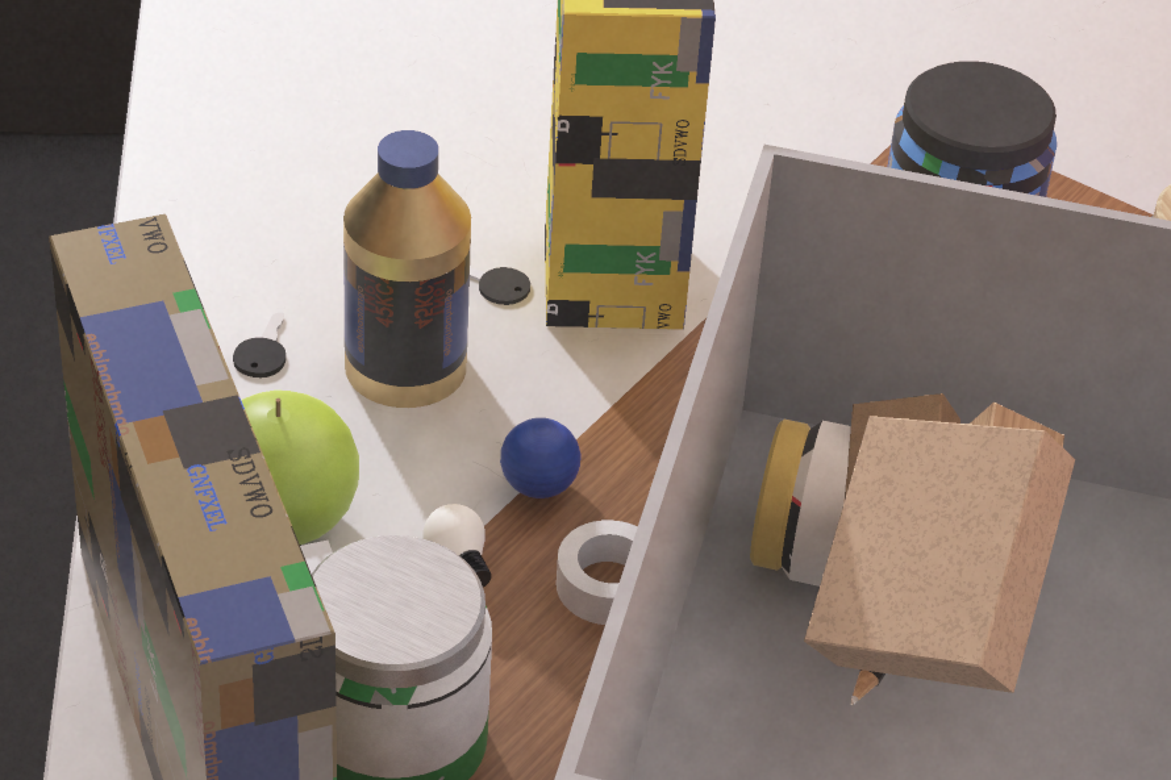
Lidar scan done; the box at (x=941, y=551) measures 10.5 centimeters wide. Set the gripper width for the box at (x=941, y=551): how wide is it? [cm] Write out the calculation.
Physical size ≈ 10.5 cm (given)
Answer: 10.5 cm
